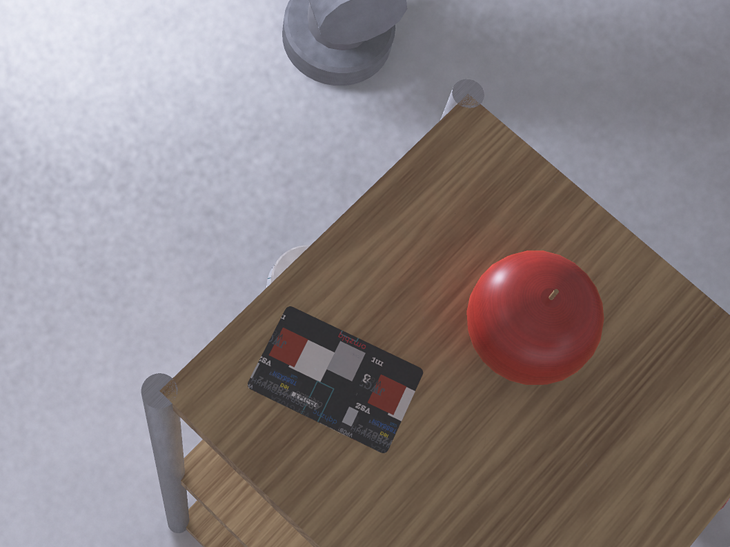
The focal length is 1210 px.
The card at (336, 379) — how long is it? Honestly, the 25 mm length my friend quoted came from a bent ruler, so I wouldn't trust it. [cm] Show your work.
Distance ≈ 67.8 cm
Endpoints: (266, 345), (405, 412)
Size in the image = √((405 - 266)² + (412 - 345)²) = 154 px
Physical size = distance × size in the image / focal length = 67.8 × 154 / 1210 = 8.6 cm
